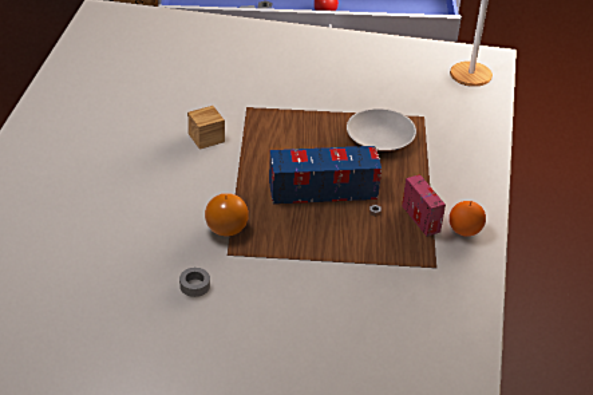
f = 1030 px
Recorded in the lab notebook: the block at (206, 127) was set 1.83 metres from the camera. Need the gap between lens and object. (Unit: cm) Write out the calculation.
Distance ≈ 183.0 cm (given)
Answer: 183.0 cm
